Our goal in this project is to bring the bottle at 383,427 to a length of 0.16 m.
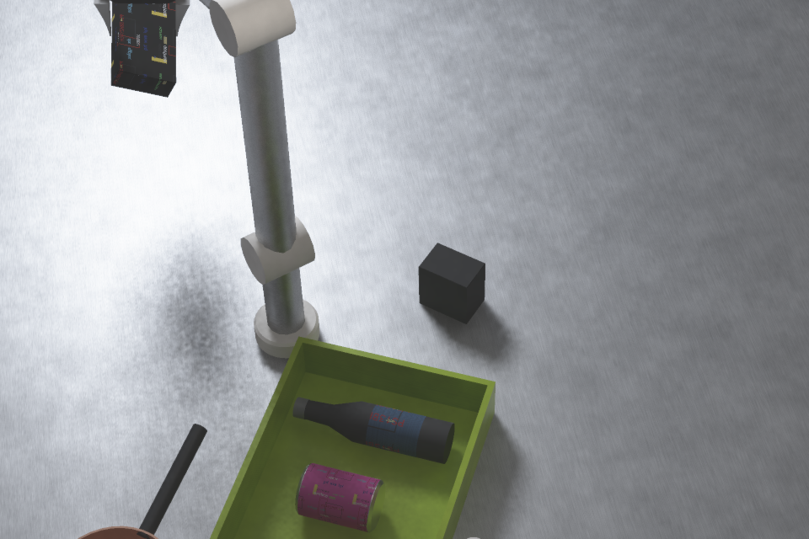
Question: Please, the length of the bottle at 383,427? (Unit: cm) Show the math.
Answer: Distance from the camera: about 240.8 cm
Endpoints: (294, 406), (452, 444)
Apparent span = sqrt((452 - 294)^2 + (444 - 406)^2) = 163 px
Focal length: about 1690 px
True span = distance from the camera * apparent span / focal length = 240.8 * 163 / 1690 = 23.2 cm
